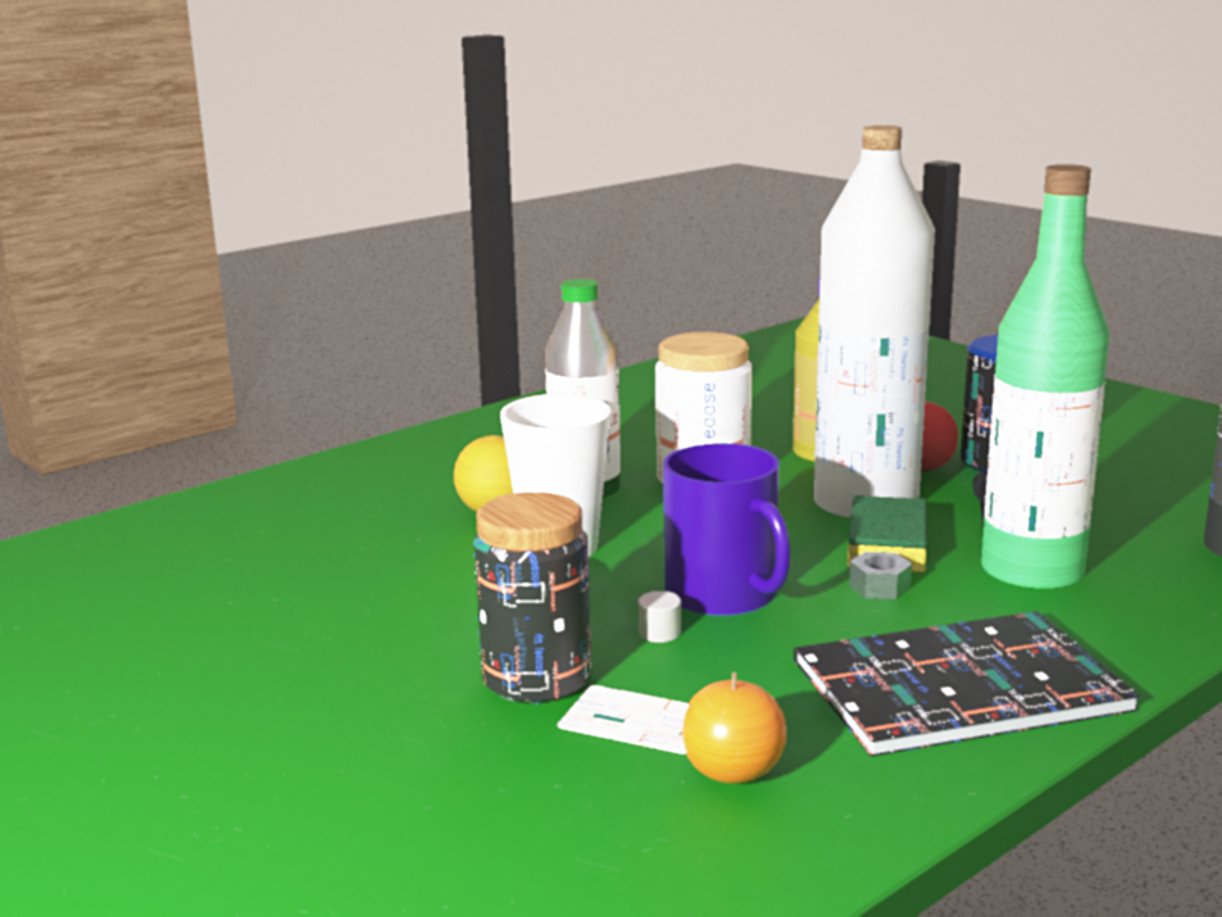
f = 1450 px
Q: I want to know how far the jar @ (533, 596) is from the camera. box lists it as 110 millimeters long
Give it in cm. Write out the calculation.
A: Real size ~ 11.0 cm, as given
Endpoints: (528, 491), (537, 702)
Size in the image = sqrt((537 - 528)**2 + (702 - 491)**2) = 211 px
Depth = focal length * real size / size in the image = 1450 * 11.0 / 211 = 75.6 cm
